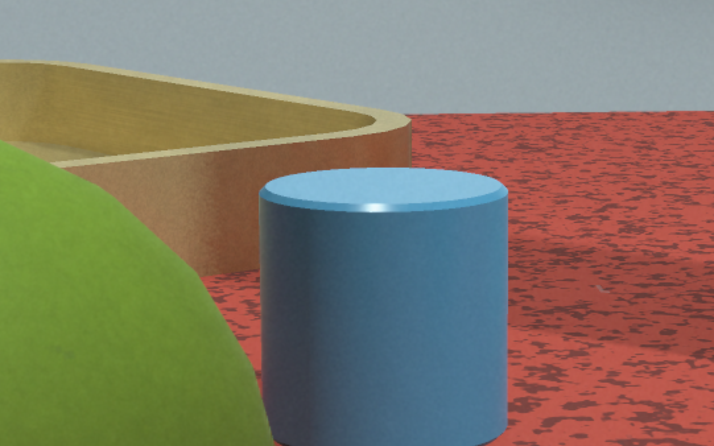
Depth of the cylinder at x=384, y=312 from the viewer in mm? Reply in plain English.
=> The range from the camera to the cylinder at x=384, y=312 is 280 mm.
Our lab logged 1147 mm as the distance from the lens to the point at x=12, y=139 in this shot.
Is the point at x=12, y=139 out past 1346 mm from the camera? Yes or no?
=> no
